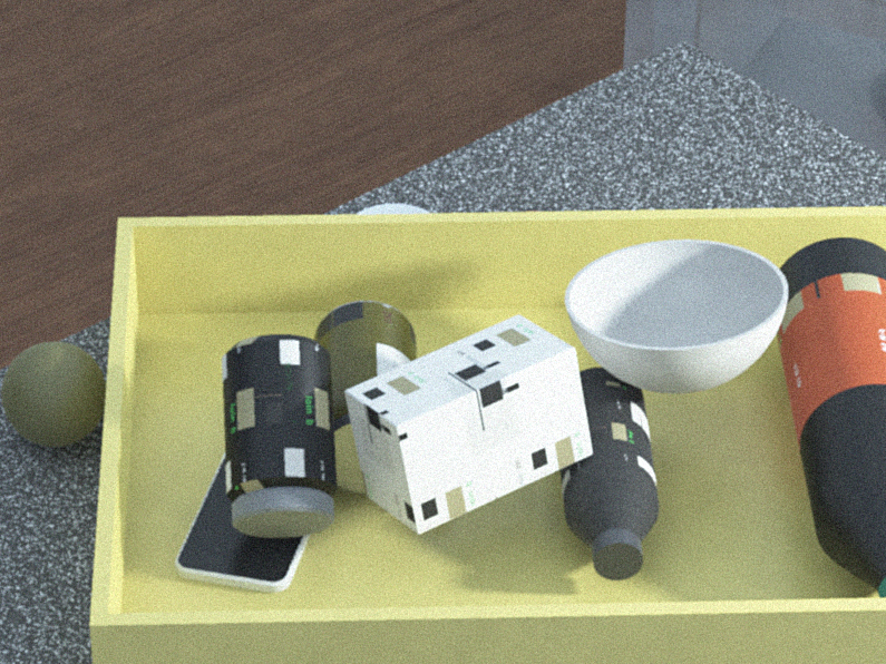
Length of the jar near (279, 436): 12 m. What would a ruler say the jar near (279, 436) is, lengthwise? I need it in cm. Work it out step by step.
12 m can't be right, so I'll go by the picture.
Distance from the camera ~ 197.8 cm
Edge pixels: (276, 334), (283, 537)
Span in pixels = sqrt((283 - 276)**2 + (537 - 334)**2) = 203 px
Focal length ~ 3280 px
Real span = distance from the camera * span in pixels / focal length = 197.8 * 203 / 3280 = 12.2 cm
